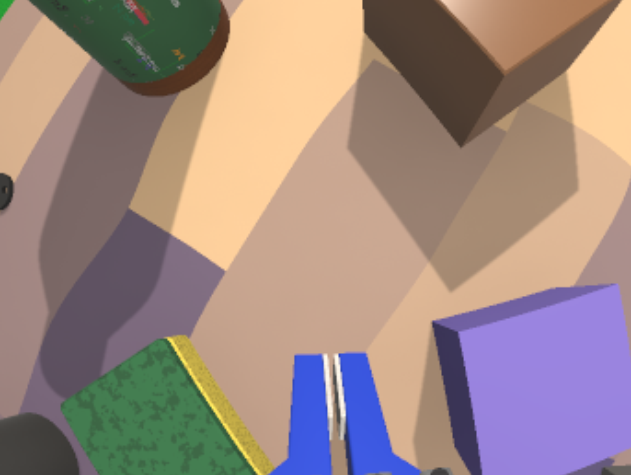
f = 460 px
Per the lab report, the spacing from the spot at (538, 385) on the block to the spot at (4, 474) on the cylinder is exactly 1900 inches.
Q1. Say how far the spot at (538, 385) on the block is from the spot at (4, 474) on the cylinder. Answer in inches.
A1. 1900 inches can't be right. It looks like about 7 inches.

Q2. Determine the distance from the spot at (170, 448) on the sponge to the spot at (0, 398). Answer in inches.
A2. 4.2 inches

